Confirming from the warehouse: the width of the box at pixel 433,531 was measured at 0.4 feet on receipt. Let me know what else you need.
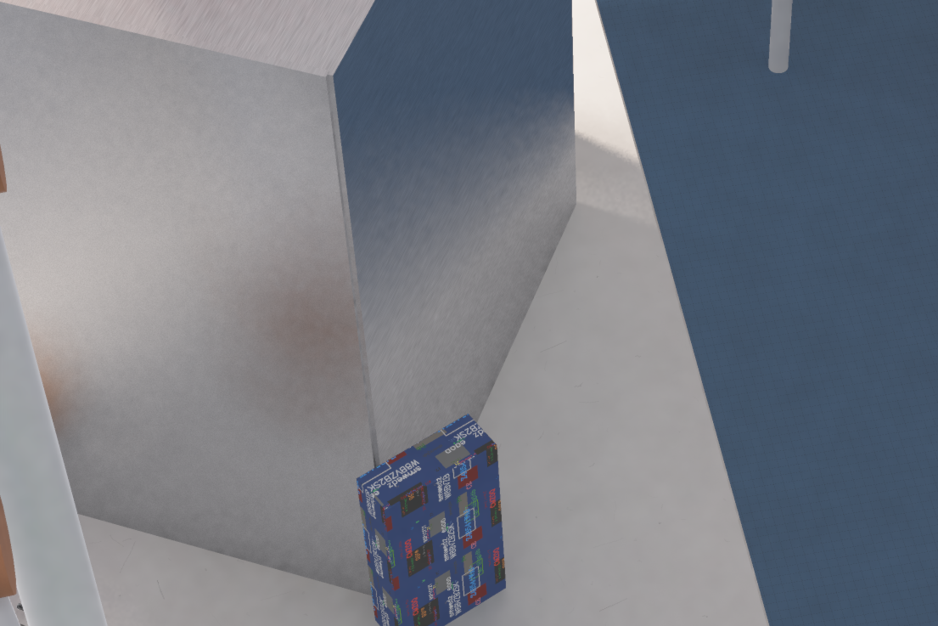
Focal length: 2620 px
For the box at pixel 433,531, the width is 0.4 feet.
